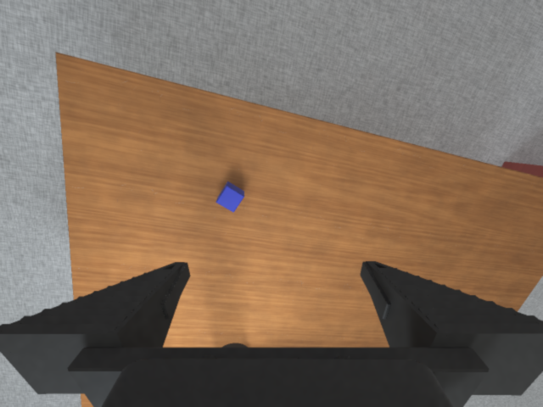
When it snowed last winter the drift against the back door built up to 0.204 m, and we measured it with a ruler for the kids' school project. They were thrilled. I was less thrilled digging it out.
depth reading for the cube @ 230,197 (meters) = 0.368
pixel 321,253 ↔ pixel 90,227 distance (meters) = 0.459
